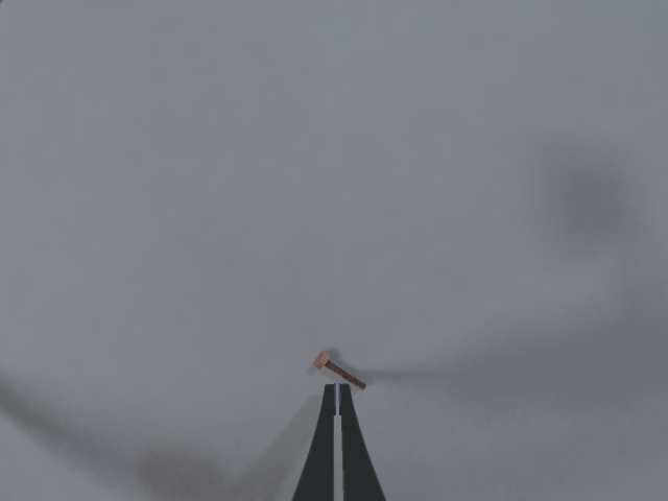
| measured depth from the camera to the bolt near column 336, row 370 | 4.7 in |
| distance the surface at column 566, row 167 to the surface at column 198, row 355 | 7.1 in |
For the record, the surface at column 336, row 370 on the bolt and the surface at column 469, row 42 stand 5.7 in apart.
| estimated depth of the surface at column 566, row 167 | 4.4 in |
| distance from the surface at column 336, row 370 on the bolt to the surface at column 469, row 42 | 5.7 in |
